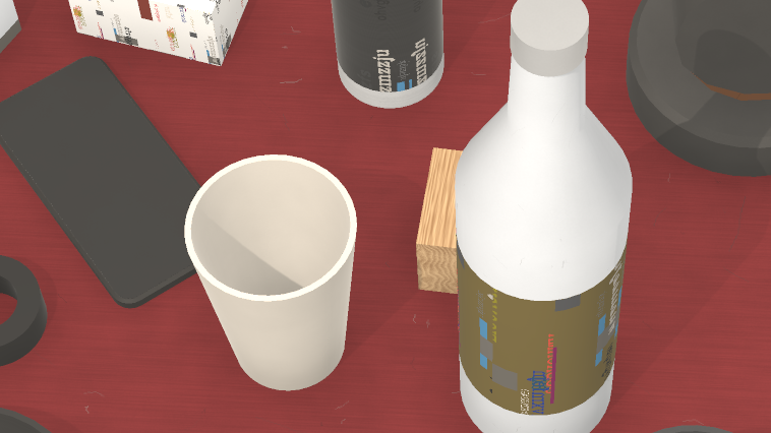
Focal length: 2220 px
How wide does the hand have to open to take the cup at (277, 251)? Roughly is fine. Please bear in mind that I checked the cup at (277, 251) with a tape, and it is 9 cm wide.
9 cm wide.
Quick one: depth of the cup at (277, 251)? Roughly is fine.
Depth: 132 cm.
